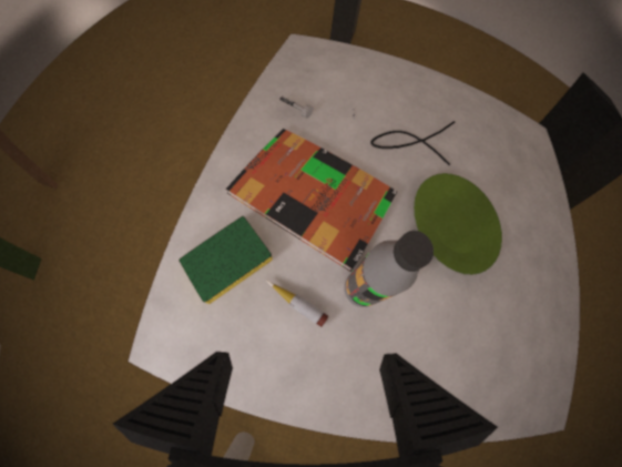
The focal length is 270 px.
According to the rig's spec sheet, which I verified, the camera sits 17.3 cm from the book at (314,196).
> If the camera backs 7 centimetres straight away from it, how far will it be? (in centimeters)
24.3 centimetres
